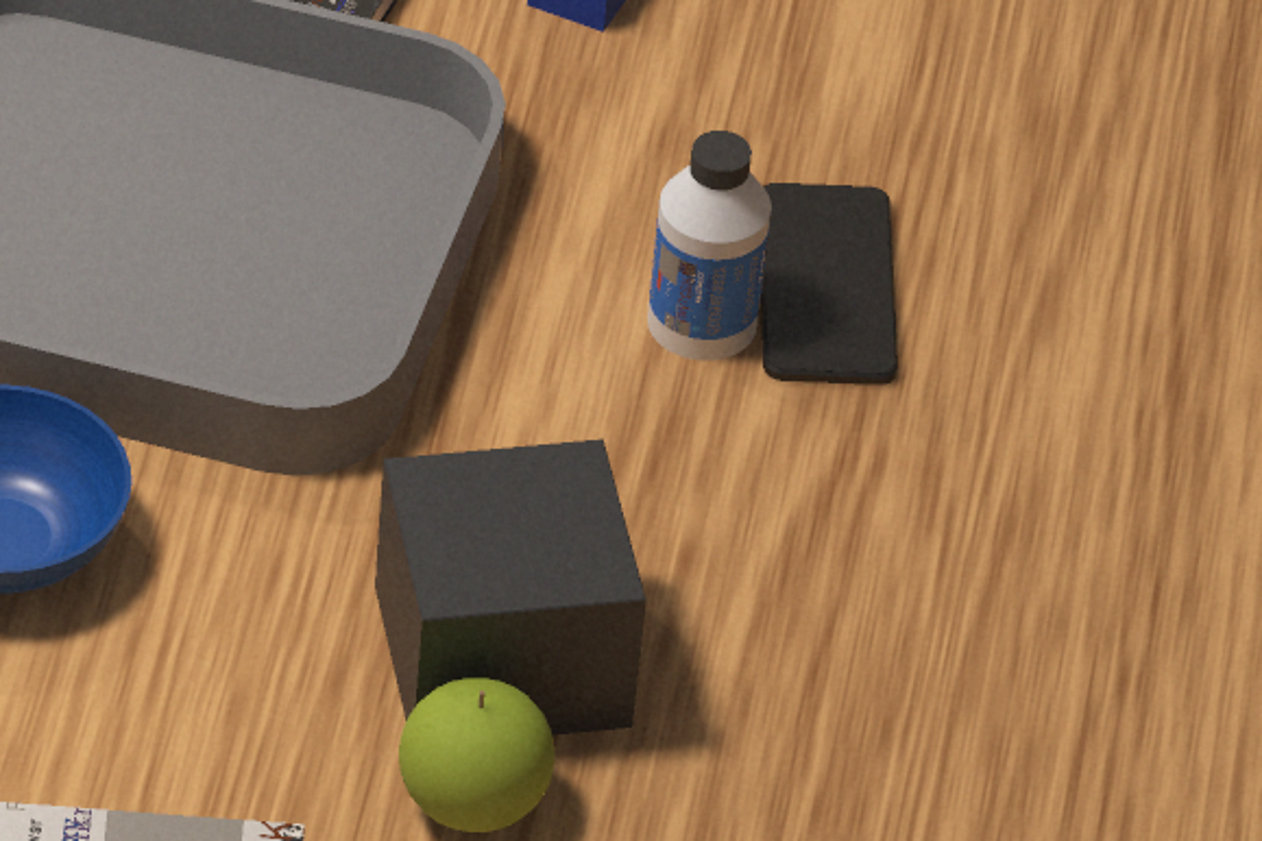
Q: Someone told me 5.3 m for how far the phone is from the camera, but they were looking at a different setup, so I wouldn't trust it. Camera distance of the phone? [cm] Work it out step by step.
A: Real size ~ 6.6 cm
Opposite edges: (763, 284), (892, 284)
Size in pixels = 892 - 763 = 129 px
Focal length ~ 6960 px
Depth = focal length * real size / size in pixels = 6960 * 6.6 / 129 = 356.1 cm
